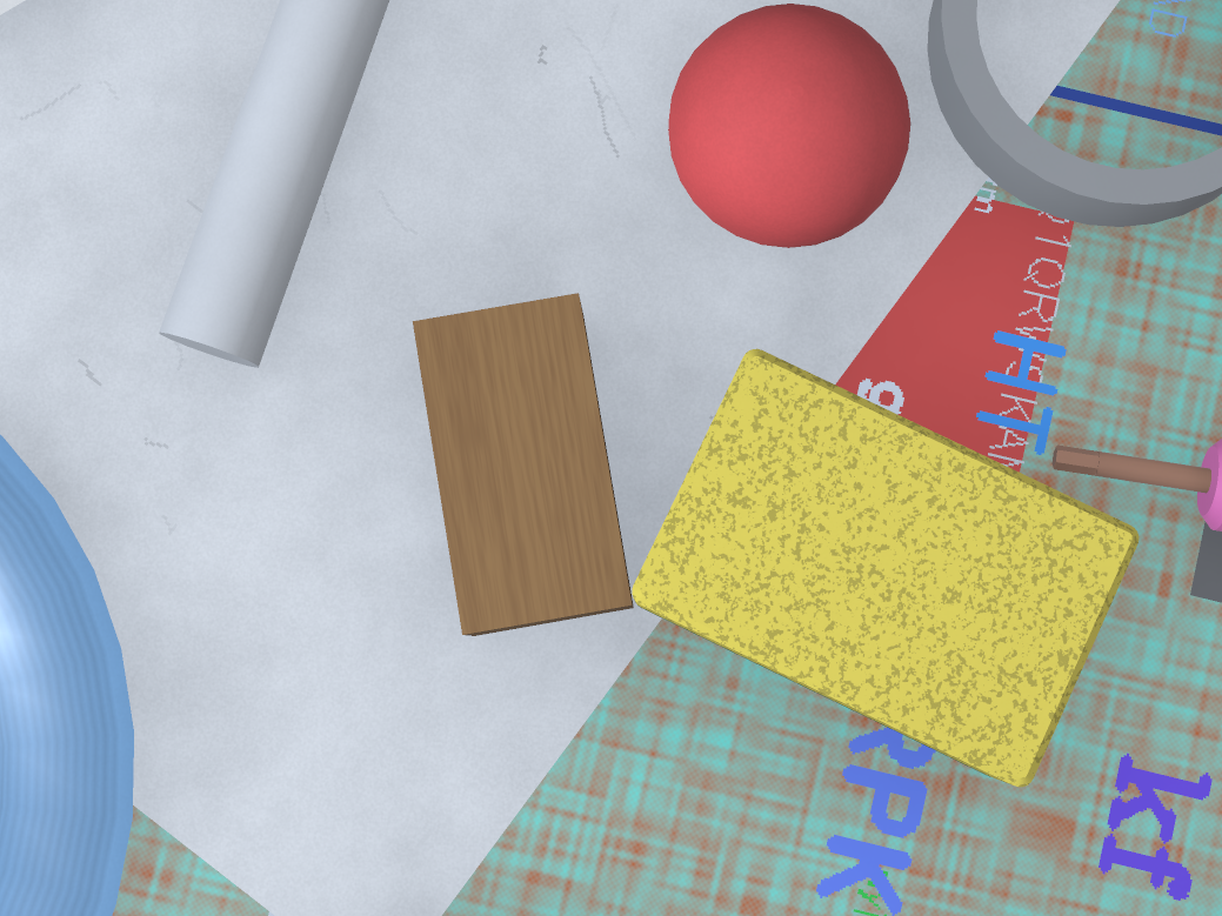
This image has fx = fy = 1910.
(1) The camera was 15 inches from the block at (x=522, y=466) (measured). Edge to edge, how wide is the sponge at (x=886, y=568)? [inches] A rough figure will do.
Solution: 2 inches
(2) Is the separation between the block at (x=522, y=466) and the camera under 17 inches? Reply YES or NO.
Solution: YES
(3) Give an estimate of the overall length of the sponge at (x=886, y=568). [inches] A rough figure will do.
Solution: 3 inches end to end.
